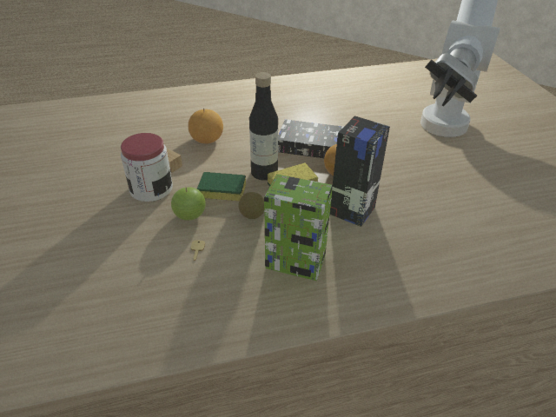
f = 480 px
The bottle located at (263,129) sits 971 mm from the camera.
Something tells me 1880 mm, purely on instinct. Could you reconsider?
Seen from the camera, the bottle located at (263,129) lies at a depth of 971 mm.
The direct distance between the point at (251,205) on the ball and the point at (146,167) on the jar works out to 218 mm.
